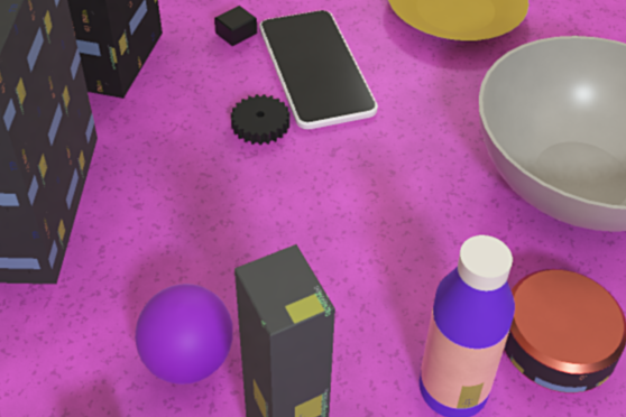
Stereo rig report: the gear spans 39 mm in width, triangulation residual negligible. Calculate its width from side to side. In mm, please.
39

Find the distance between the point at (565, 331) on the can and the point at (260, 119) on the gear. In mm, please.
238

